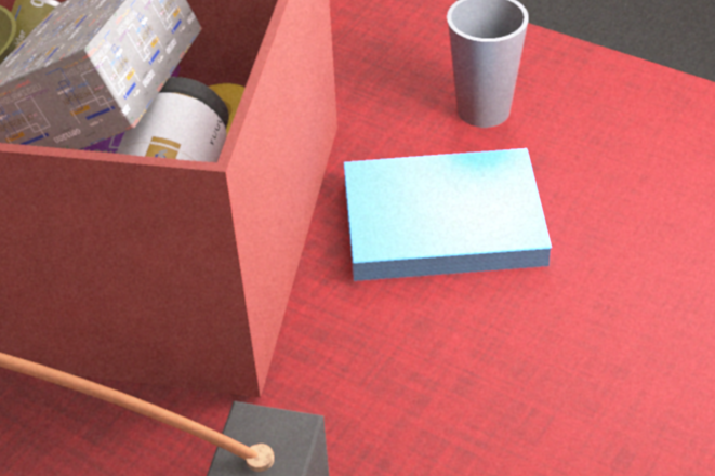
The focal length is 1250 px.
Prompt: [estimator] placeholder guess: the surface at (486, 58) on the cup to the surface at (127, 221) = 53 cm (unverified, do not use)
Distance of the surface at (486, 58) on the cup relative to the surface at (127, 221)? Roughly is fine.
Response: Straight-line distance, the surface at (486, 58) on the cup to the surface at (127, 221): 38 cm.

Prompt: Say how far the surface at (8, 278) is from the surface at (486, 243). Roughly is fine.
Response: Taking depth into account, the surface at (8, 278) and the surface at (486, 243) are 36 cm apart.

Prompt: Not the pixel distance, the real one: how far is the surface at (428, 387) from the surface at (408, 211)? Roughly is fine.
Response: Between the surface at (428, 387) and the surface at (408, 211), the distance is 16 cm.

